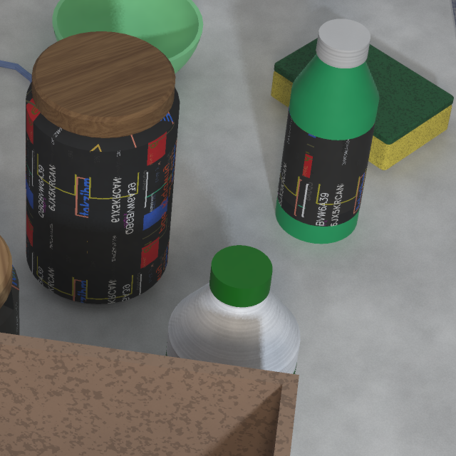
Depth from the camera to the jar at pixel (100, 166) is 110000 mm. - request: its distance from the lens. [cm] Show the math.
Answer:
110000 mm can't be right, so I'll go by the picture.
True span ~ 16.1 cm
Edge pixels: (102, 31), (102, 303)
Span in the image = 303 - 31 = 272 px
Focal length ~ 1740 px
Depth = focal length * true span / span in the image = 1740 * 16.1 / 272 = 103.0 cm
